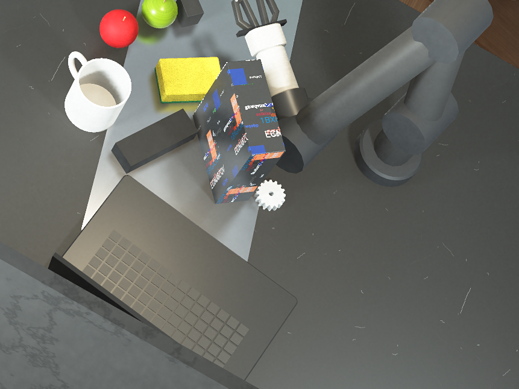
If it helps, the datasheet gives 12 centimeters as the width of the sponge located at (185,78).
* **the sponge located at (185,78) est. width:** 12 centimeters
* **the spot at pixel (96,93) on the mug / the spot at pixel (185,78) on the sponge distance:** 18 centimeters
